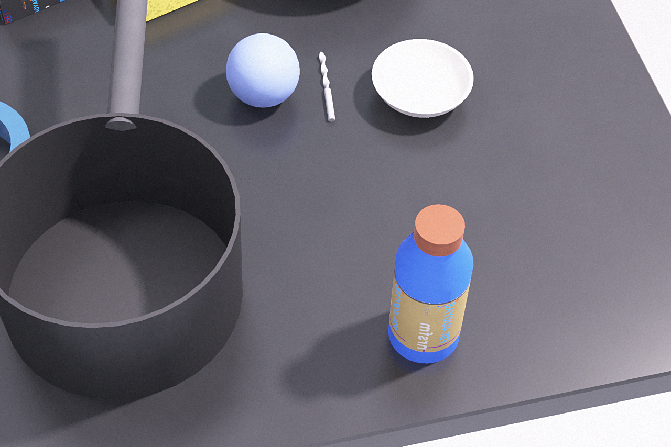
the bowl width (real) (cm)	7.8
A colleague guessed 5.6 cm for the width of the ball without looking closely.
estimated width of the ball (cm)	5.5
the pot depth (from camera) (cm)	87.6
